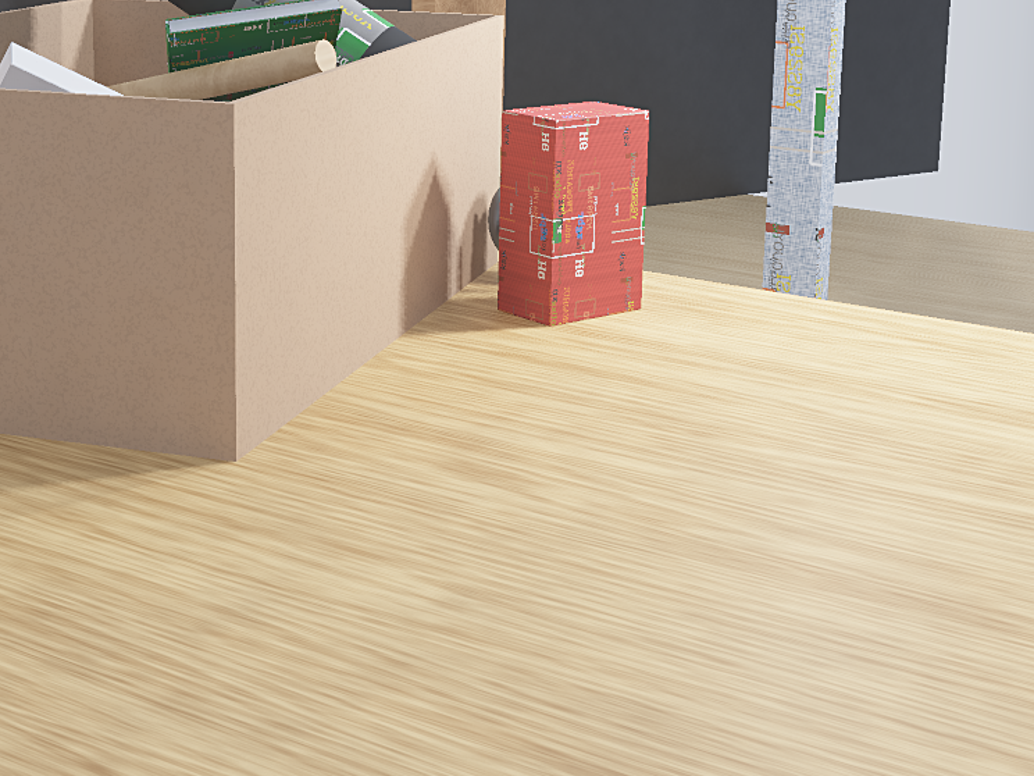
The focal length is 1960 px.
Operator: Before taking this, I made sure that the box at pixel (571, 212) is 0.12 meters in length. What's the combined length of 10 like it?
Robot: That comes to 1.2 meters.
